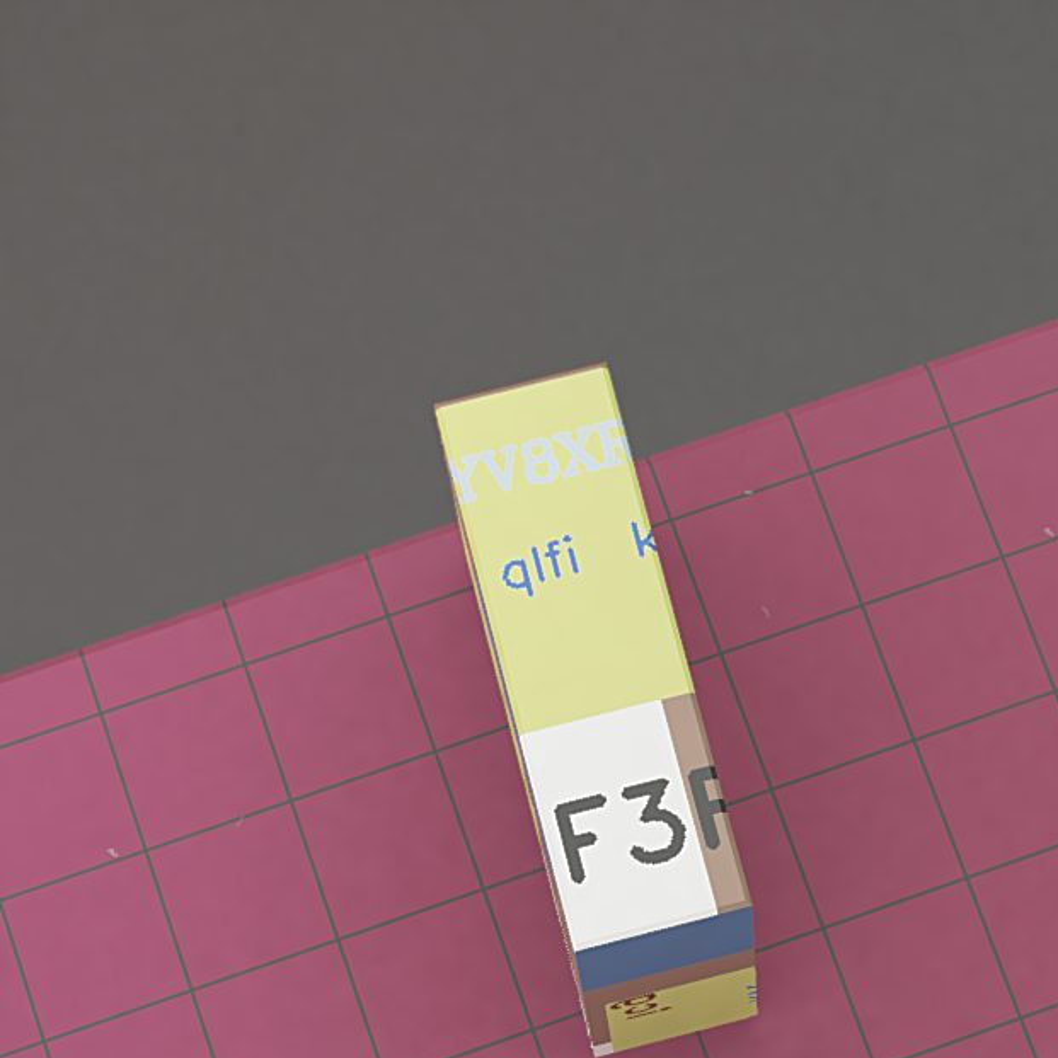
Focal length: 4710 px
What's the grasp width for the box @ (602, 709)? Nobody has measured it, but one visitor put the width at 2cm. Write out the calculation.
Depth ≈ 69.3 cm
Edges: (511, 731), (692, 685)
Apparent size = sqrt((692 - 511)^2 + (731 - 685)^2) = 187 px
True size = depth * apparent size / focal length = 69.3 * 187 / 4710 = 2.8 cm
